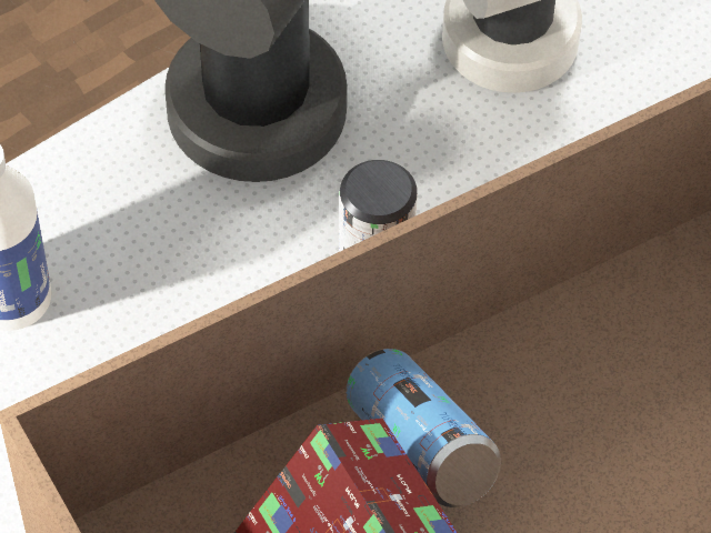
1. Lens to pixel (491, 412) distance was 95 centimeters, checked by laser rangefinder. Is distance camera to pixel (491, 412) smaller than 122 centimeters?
Yes.
